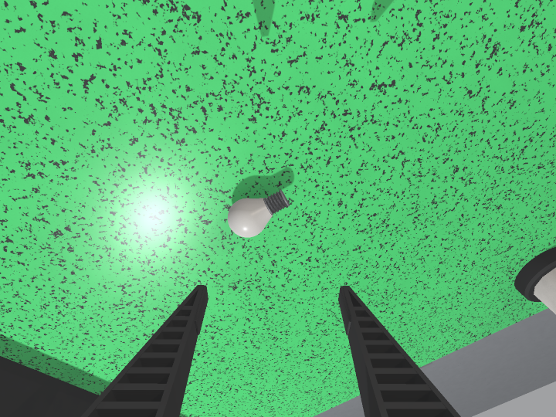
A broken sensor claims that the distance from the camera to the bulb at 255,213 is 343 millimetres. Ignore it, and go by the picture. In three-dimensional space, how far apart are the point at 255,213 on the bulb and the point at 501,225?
300 millimetres

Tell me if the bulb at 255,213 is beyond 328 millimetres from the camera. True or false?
False

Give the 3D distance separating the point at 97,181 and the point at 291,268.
203 millimetres

